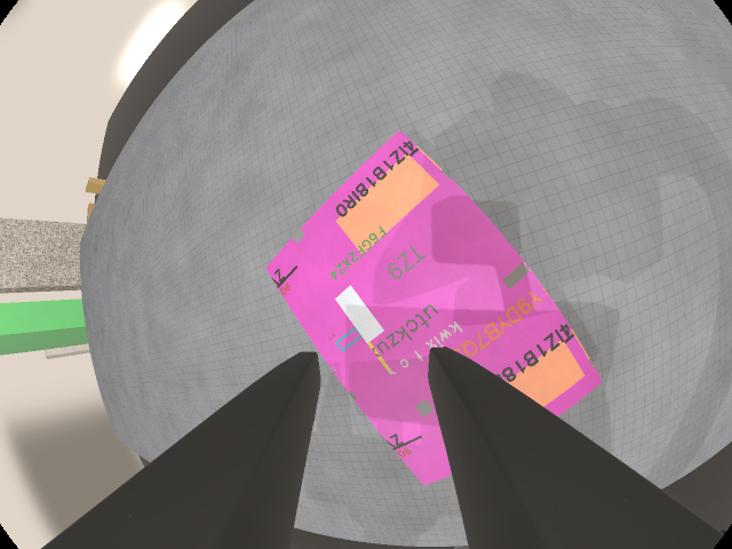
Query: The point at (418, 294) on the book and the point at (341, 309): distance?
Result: 47 mm
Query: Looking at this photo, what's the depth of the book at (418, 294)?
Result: 144 mm
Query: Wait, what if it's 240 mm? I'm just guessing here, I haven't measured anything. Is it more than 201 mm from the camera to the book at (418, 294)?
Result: No
